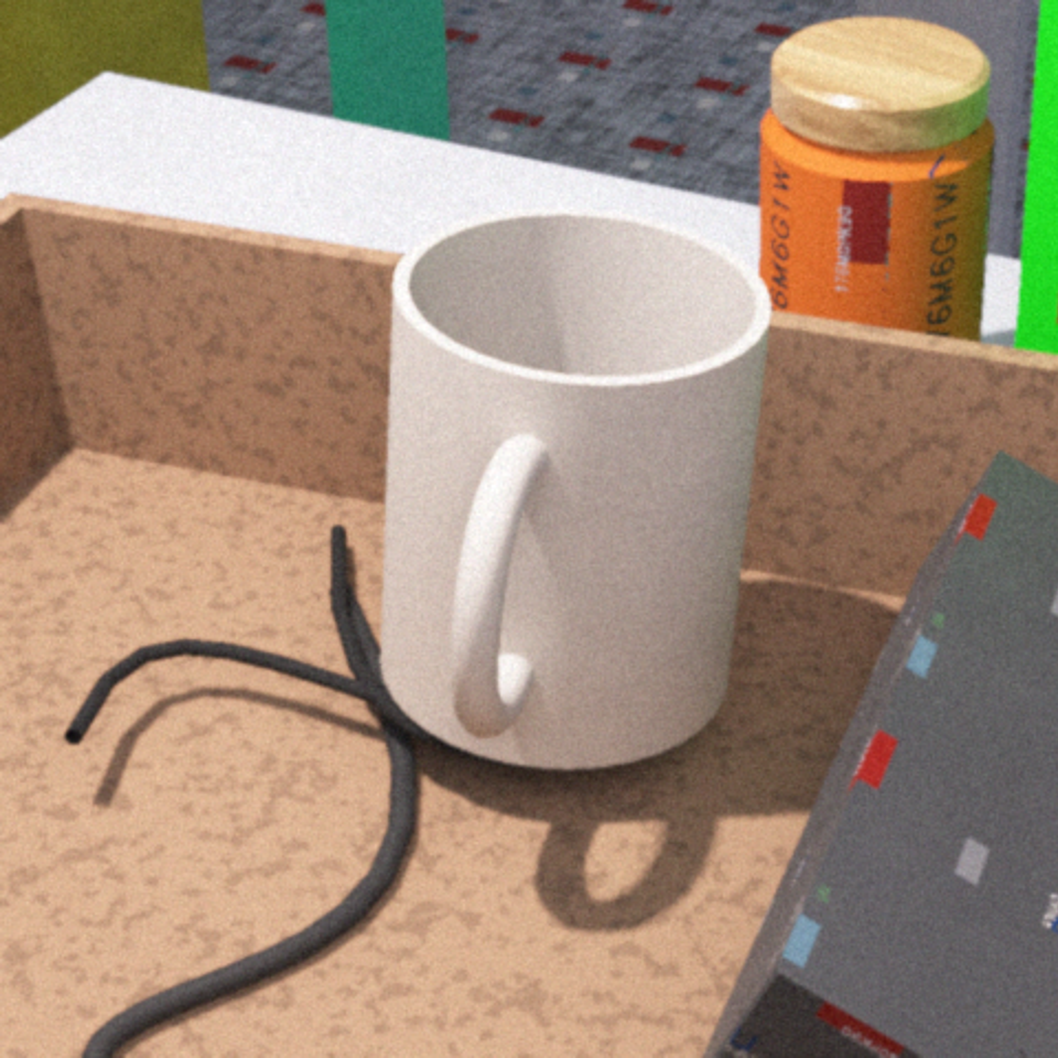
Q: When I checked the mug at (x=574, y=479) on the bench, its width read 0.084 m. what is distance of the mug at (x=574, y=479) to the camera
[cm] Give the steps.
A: Real span ≈ 8.4 cm (given)
Edge pixels: (386, 482), (747, 495)
Span in pixels = √((747 − 386)² + (495 − 482)²) = 361 px
Focal length ≈ 2790 px
Distance = focal length × real span ÷ span in pixels = 2790 × 8.4 ÷ 361 = 64.9 cm
